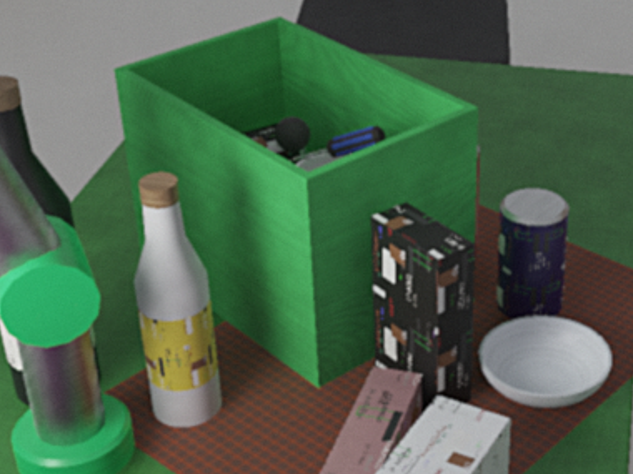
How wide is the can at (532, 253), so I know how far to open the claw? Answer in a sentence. I'd say 0.064 meters.
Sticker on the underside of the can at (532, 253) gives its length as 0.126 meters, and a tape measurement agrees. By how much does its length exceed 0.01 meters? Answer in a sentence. That would be 0.116 meters.
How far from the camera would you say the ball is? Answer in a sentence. The camera is 1.235 meters from the ball.
